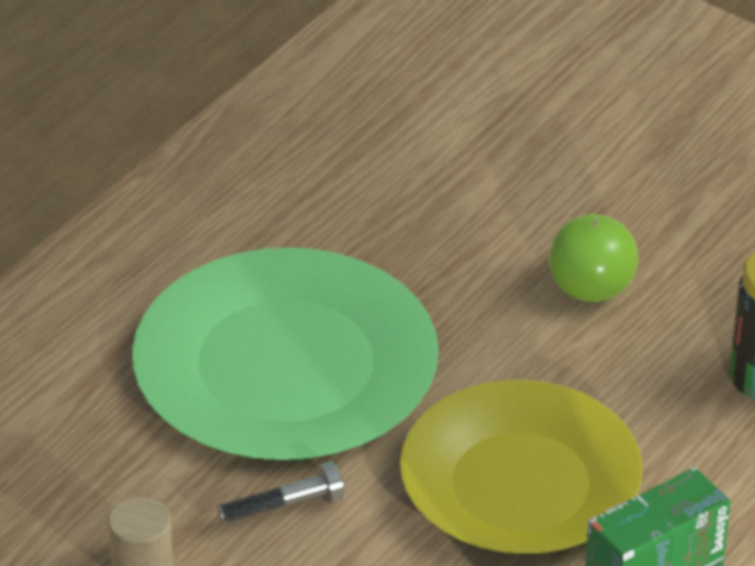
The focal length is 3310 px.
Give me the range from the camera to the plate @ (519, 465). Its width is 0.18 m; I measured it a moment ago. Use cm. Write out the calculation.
True size = 18.0 cm (as stated)
Edges: (401, 465), (642, 465)
Apparent size = 642 − 401 = 241 px
Depth = focal length × true size / apparent size = 3310 × 18.0 / 241 = 247.2 cm
